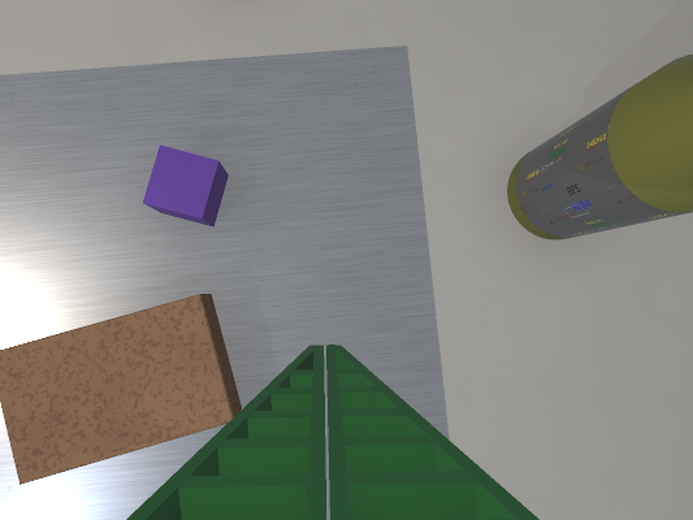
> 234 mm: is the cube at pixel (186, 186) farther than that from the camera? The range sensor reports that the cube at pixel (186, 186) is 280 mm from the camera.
Yes.
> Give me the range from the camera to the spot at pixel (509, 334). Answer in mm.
326 mm.
